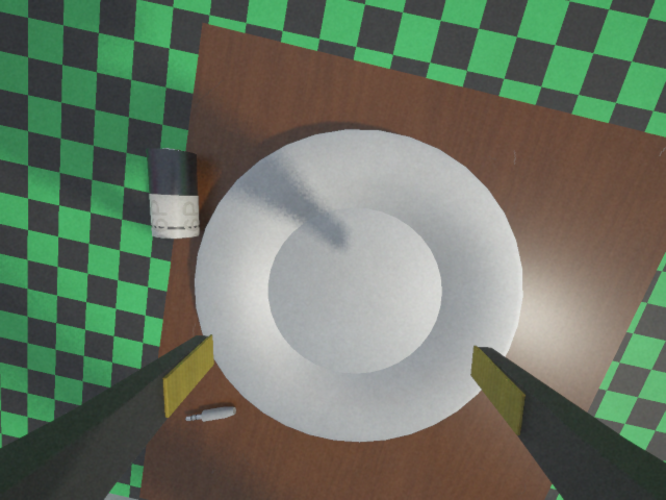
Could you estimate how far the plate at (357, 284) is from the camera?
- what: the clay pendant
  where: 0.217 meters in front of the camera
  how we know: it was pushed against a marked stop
0.186 meters

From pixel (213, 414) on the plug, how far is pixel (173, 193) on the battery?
0.16 meters

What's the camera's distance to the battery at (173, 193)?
0.16 meters

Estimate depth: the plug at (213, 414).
0.208 meters

